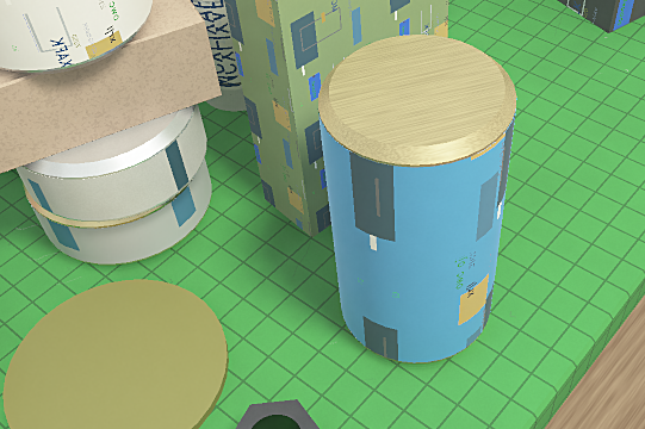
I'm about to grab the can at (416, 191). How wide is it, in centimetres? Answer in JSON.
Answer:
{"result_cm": 6.1}
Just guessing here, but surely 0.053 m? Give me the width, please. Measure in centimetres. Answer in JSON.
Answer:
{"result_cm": 6.1}
